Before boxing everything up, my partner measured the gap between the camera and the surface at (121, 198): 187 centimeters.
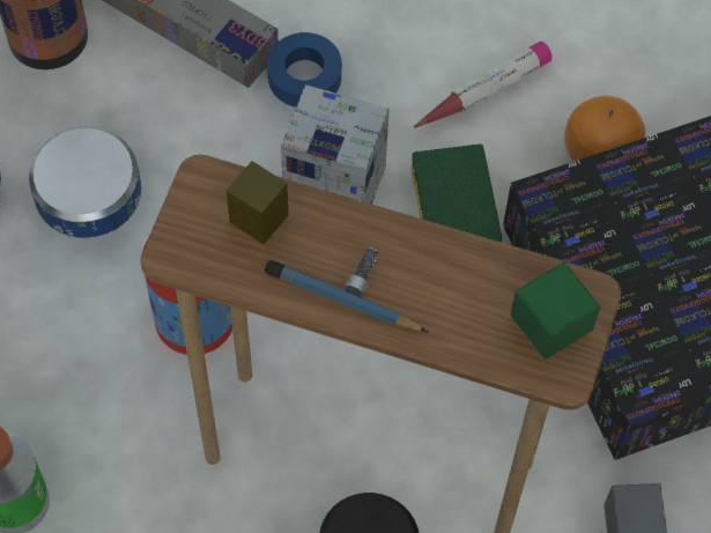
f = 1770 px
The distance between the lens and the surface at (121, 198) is 187 centimeters.
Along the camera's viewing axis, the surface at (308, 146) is 181 centimeters out.
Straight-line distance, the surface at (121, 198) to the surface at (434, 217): 33 centimeters.
